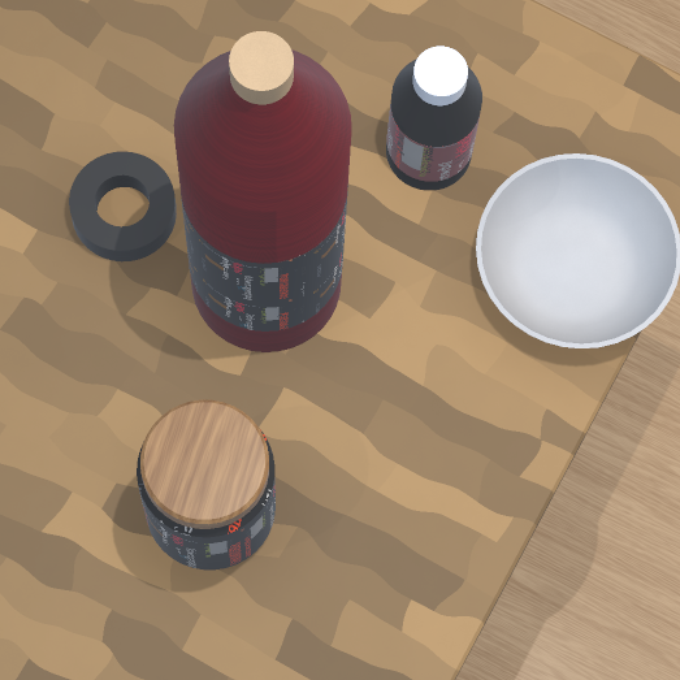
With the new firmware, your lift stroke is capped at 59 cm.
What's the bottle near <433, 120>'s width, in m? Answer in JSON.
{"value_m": 0.05}
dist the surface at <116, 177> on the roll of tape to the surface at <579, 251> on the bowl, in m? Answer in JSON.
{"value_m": 0.28}
